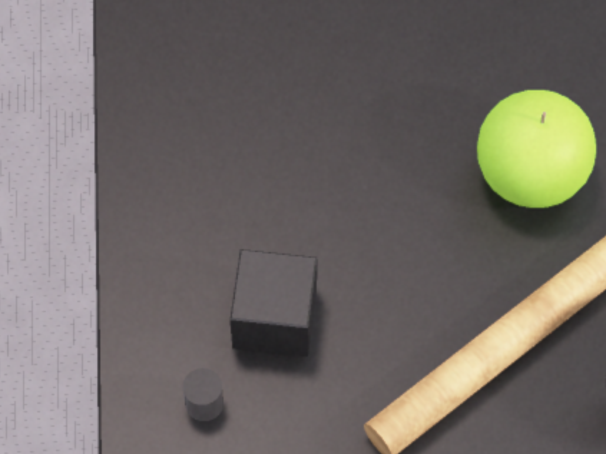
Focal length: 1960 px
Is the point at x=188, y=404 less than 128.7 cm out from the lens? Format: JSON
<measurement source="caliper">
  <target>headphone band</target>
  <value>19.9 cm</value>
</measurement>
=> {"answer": true}
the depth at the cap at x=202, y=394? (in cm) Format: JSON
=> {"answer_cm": 110.2}
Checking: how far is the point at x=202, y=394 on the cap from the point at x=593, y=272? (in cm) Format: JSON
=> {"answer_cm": 23.9}
